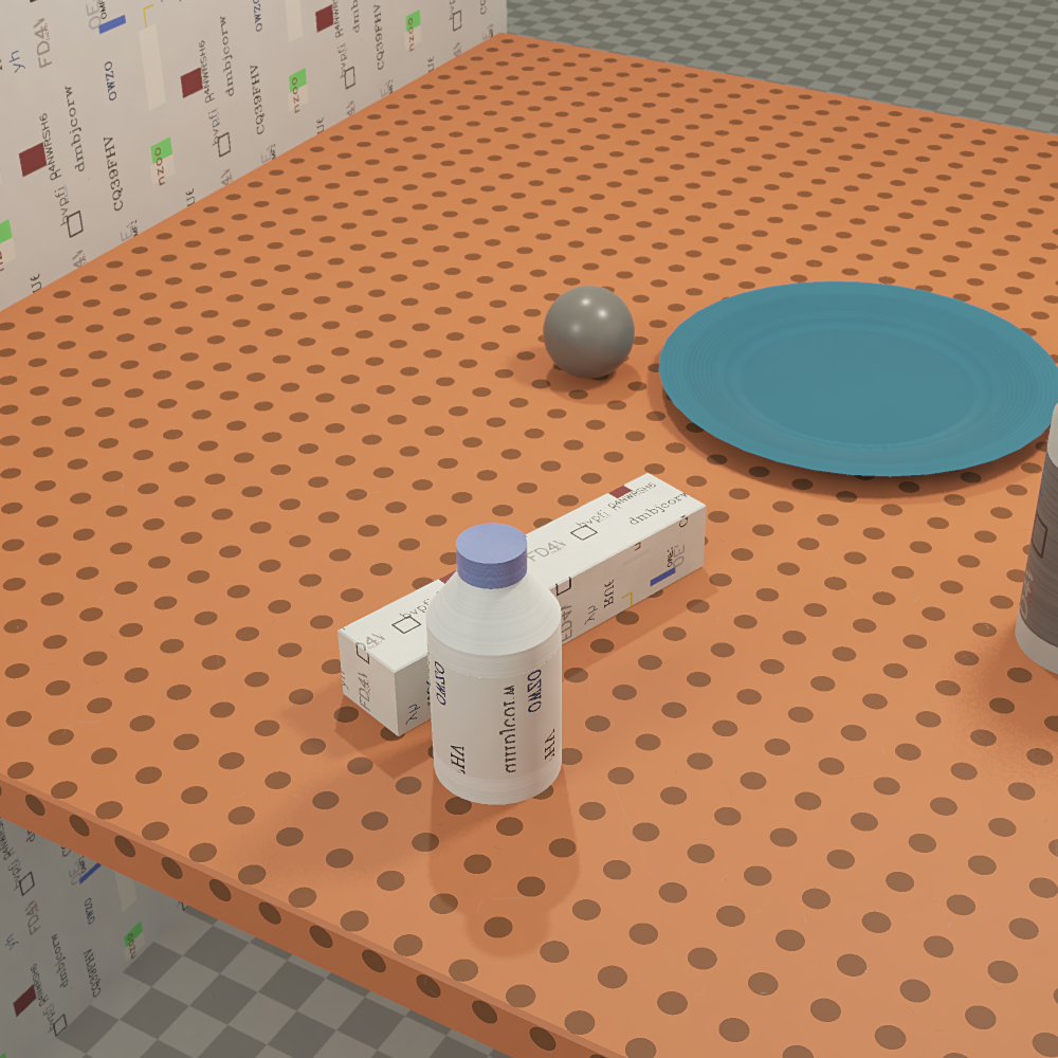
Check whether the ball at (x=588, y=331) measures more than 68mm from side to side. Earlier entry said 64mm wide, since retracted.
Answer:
Nope
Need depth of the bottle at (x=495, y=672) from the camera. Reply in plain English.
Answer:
Approximately 757mm.
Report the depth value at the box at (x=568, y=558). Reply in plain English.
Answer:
I'd estimate 887mm.
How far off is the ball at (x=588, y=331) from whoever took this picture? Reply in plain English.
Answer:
The ball at (x=588, y=331) sits about 1079mm away.
